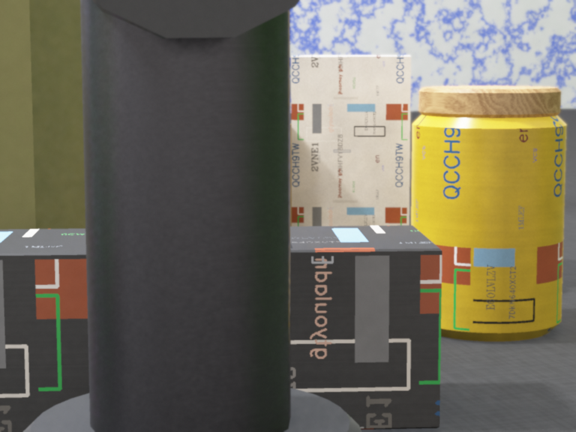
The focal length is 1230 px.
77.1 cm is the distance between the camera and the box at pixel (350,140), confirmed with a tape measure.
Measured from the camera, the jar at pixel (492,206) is 63.4 cm away.
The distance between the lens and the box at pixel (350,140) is 77.1 cm.
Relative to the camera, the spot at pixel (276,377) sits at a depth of 37.3 cm.
